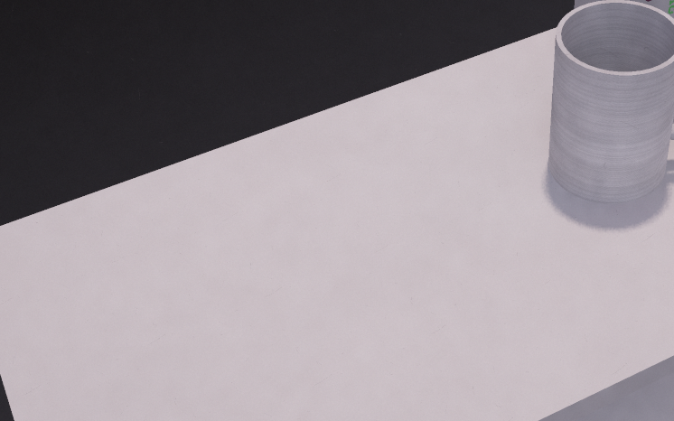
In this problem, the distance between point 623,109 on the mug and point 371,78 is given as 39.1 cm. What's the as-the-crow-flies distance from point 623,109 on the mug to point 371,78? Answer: 39.1 cm
